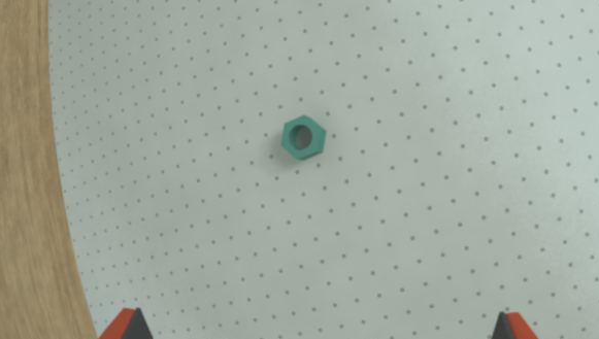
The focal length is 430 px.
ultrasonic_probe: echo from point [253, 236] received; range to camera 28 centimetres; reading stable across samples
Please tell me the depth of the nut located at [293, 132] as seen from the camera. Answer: roughly 26.4 centimetres
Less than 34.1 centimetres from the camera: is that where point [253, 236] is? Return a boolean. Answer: true
